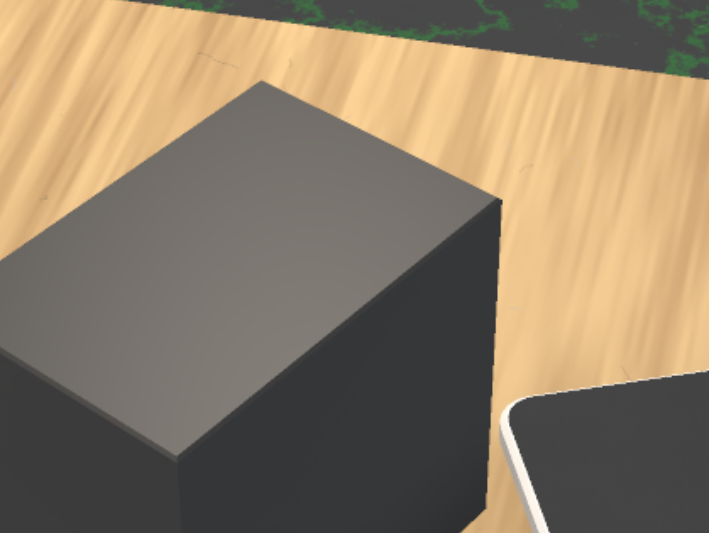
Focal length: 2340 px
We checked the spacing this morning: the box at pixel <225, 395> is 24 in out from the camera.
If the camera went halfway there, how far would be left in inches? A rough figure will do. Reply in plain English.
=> That would be 12 in.
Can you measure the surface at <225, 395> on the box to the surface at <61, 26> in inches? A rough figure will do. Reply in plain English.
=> The vector from the surface at <225, 395> on the box to the surface at <61, 26> has a length of 15 in.
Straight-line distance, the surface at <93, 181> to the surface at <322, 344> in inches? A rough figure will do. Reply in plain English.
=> The straight-line distance between the surface at <93, 181> and the surface at <322, 344> is 11 in.
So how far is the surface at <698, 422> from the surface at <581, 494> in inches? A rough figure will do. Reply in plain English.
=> The direct distance between the surface at <698, 422> and the surface at <581, 494> works out to 2 in.
